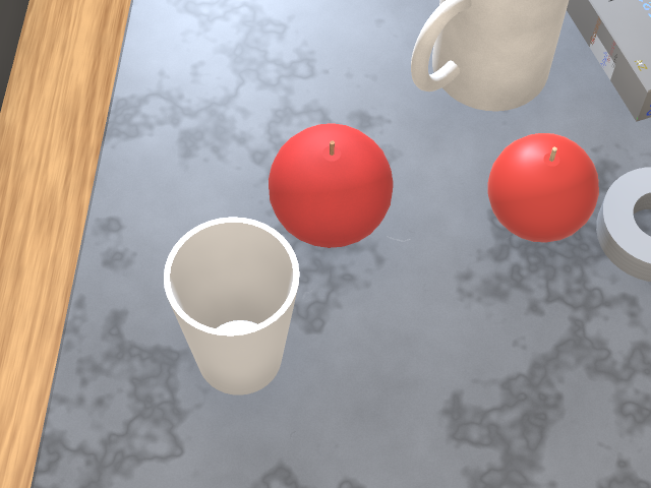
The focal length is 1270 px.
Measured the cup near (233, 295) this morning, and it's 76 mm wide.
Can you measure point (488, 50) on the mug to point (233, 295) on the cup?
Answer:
about 254 mm
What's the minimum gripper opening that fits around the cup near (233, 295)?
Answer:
76 mm
